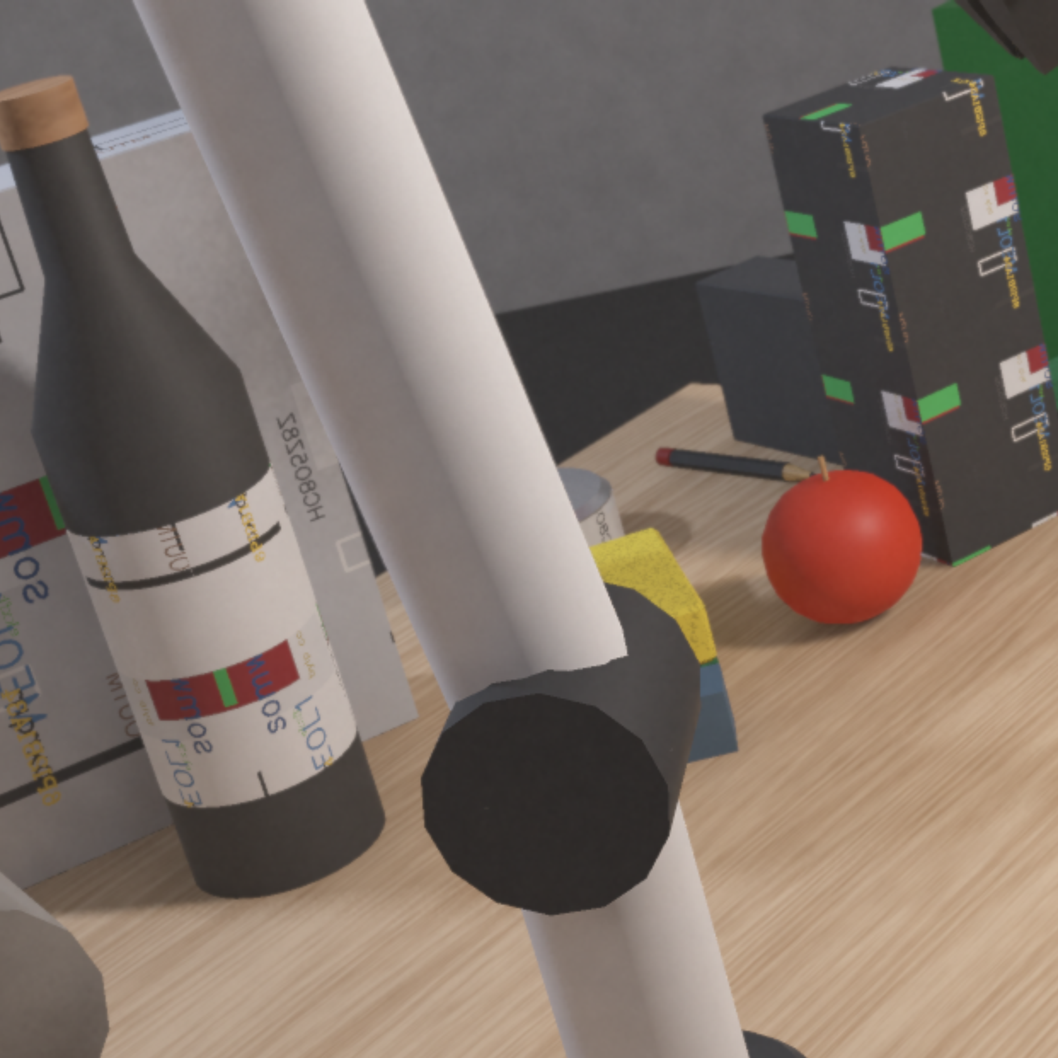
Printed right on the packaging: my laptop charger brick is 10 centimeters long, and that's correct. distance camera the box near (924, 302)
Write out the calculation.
Physical size ≈ 20.9 cm
Edge pixels: (872, 74), (981, 553)
Apparent size = √((981 − 872)² + (553 − 74)²) = 491 px
Focal length ≈ 2450 px
Depth = focal length × physical size / apparent size = 2450 × 20.9 / 491 = 104.3 cm
